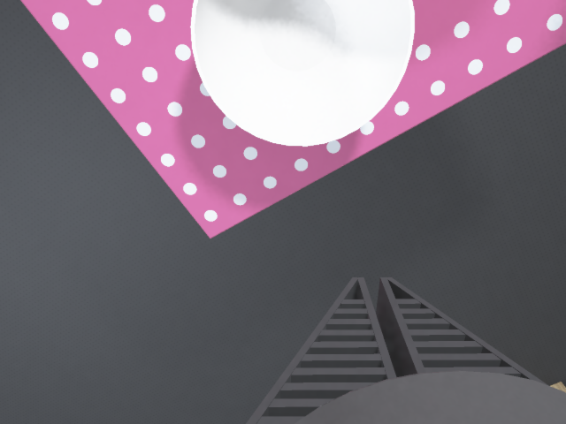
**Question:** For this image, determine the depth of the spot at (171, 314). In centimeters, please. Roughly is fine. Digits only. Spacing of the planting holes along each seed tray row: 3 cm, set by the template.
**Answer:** 158

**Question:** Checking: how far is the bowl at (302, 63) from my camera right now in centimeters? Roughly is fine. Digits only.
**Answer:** 45

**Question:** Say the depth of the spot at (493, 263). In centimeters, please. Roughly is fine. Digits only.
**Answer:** 153

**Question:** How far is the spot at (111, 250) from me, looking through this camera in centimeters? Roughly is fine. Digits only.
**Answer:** 145

